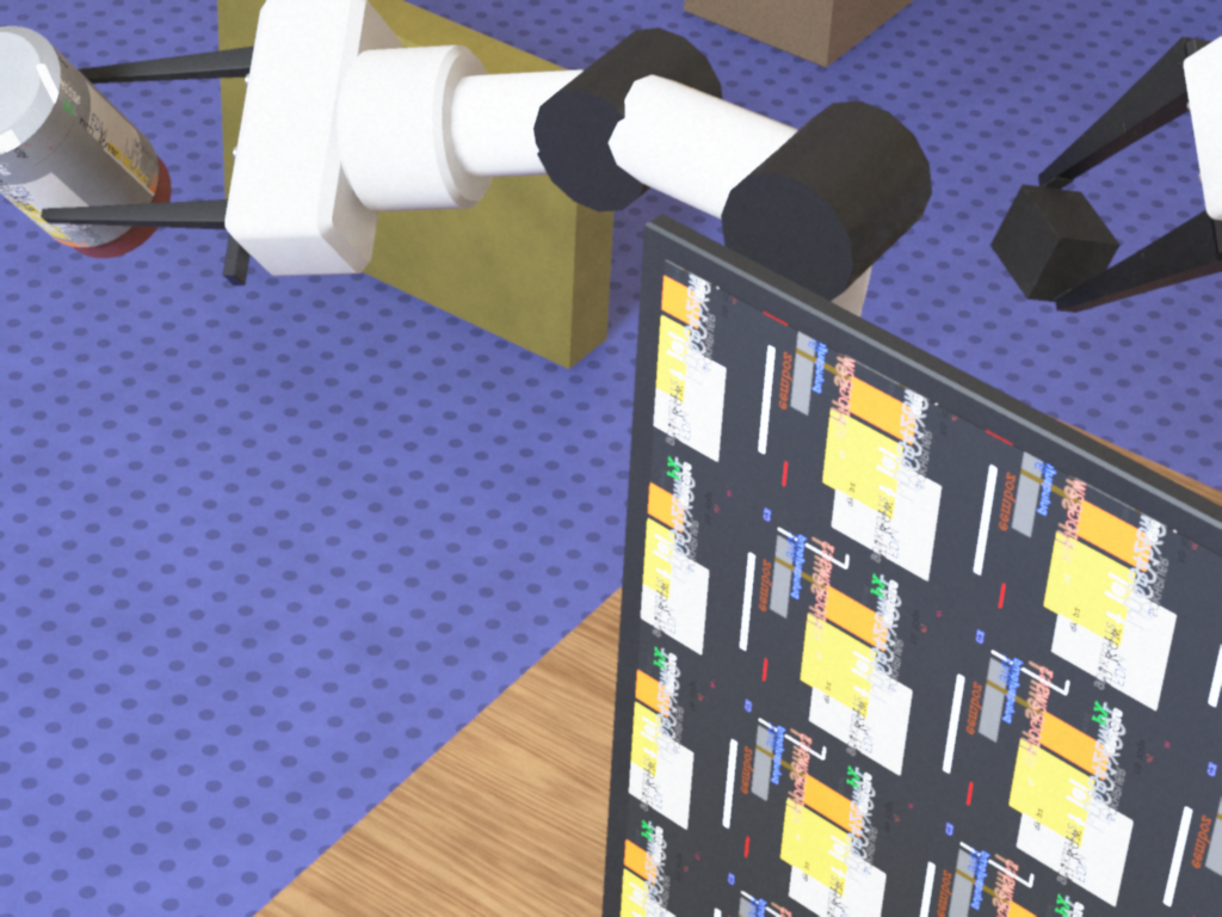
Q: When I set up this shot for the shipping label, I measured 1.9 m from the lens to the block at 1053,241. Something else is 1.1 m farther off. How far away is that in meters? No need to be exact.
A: 3
